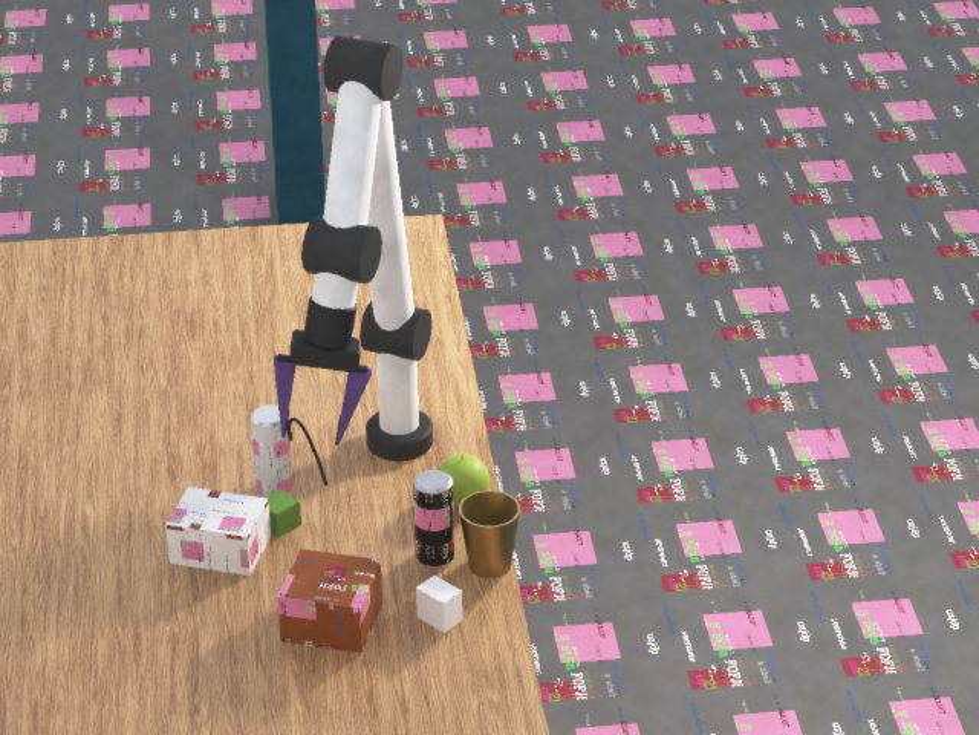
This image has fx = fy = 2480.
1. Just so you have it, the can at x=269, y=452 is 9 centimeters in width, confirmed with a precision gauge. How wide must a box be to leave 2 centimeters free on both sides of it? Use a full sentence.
Going by the figure you gave, it's 13 centimeters.
